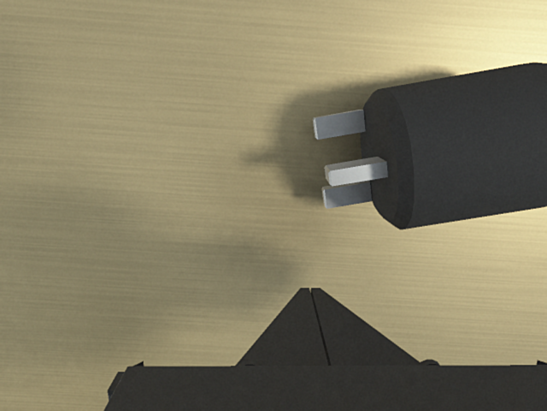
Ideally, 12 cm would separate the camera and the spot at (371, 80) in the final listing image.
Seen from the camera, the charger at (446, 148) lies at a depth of 7.9 cm.
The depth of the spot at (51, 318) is 13.8 cm.
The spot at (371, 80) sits 11.3 cm from the camera.
